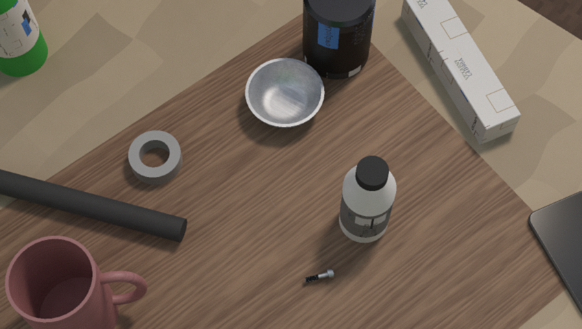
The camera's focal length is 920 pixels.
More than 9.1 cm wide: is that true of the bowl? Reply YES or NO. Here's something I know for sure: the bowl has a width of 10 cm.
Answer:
YES
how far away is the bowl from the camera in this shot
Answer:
The bowl sits 121.8 cm from the camera.
